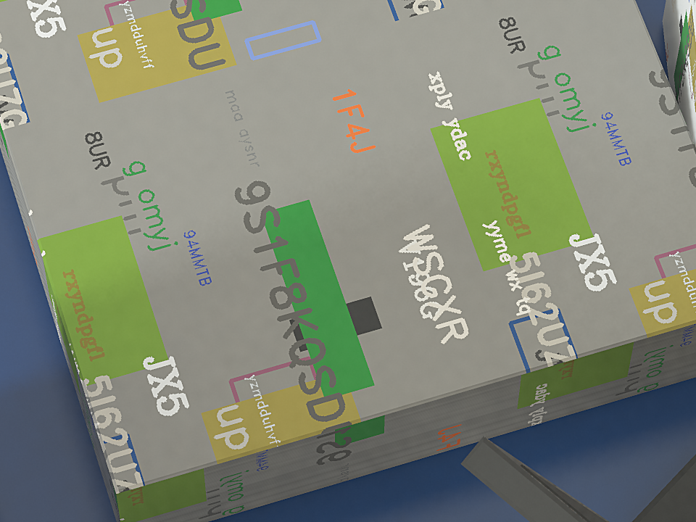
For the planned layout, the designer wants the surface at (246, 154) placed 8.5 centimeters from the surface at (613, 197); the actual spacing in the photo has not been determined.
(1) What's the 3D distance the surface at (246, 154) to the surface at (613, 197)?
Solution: They're about 10.6 centimeters apart.
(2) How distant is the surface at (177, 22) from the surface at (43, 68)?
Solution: Around 4.1 centimeters, point to point.
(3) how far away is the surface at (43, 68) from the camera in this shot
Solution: The camera is 97.9 centimeters from the surface at (43, 68).
